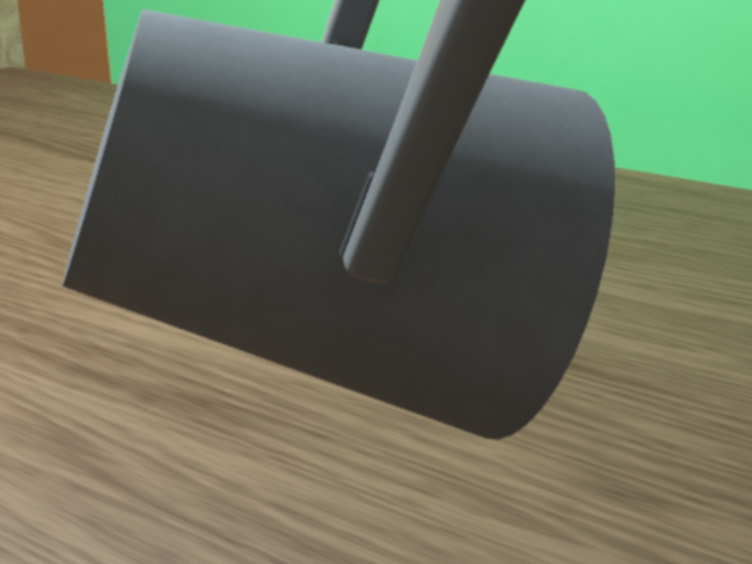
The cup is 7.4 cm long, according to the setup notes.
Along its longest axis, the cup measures 7.4 cm.
